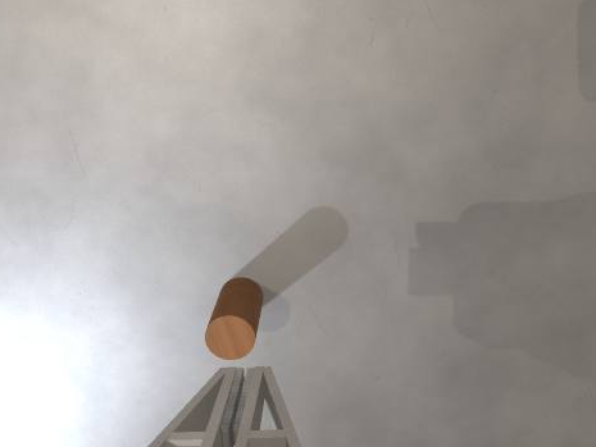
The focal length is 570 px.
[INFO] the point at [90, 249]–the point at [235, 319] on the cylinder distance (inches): 4
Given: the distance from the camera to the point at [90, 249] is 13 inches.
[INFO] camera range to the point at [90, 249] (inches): 13
